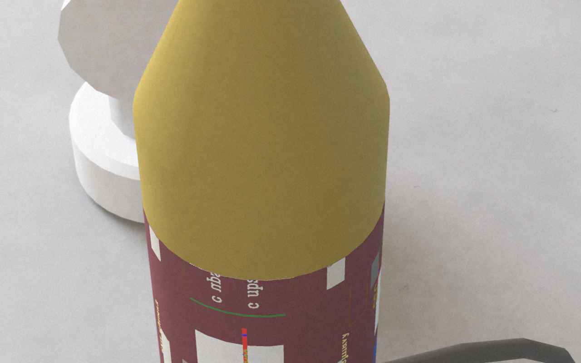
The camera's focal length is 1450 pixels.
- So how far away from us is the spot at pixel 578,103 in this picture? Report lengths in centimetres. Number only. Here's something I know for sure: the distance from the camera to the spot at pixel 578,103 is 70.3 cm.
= 70.3
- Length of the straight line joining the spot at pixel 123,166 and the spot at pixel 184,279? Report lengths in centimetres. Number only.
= 19.4
